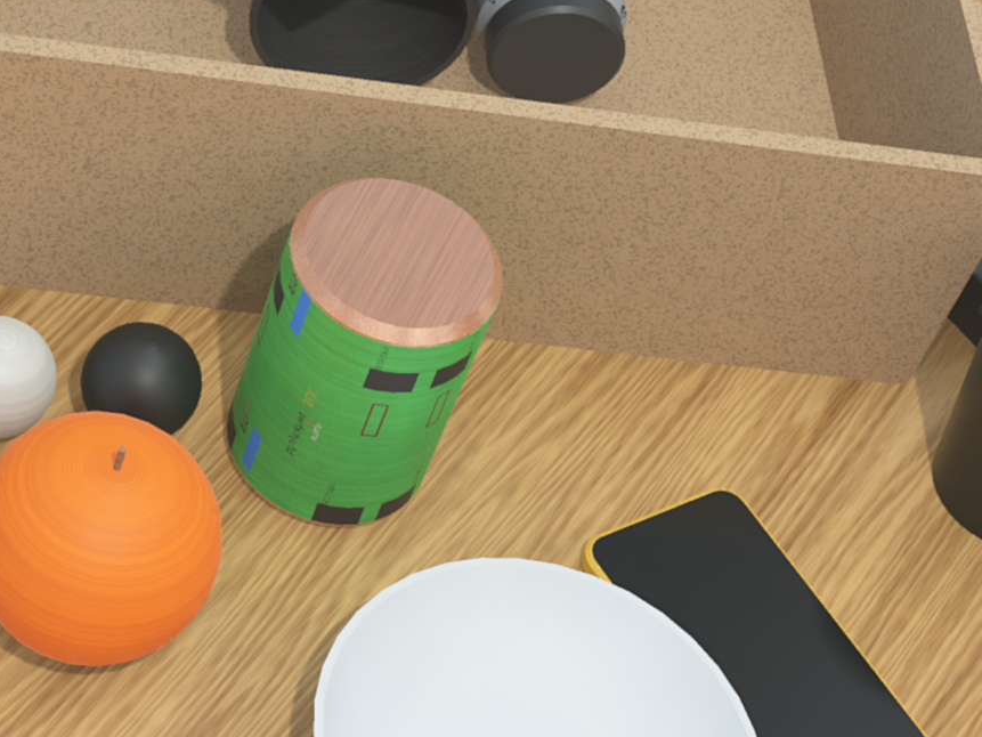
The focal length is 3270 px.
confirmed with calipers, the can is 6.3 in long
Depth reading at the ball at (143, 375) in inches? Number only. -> 56.5
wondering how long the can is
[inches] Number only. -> 6.3
